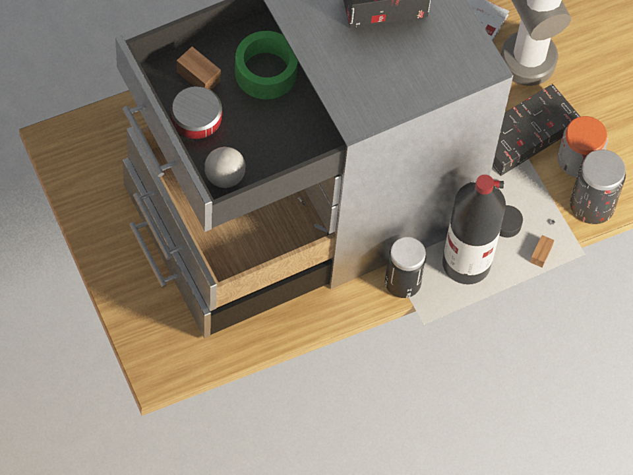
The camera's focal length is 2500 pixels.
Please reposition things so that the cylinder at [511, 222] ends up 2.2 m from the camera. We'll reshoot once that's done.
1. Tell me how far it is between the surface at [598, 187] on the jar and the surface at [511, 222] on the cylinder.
0.2 m
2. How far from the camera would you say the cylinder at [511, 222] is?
4.5 m
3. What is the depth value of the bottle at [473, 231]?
4.3 m
